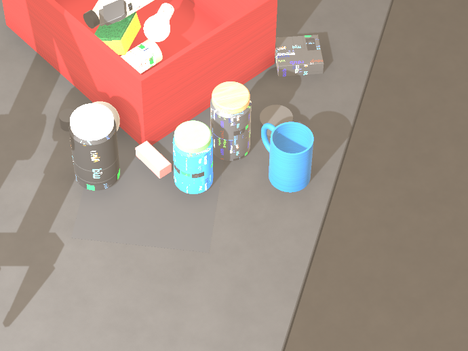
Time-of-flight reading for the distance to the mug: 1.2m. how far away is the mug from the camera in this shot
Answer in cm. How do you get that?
Depth = 120.0 cm, as given
So the depth is 120.0 cm.
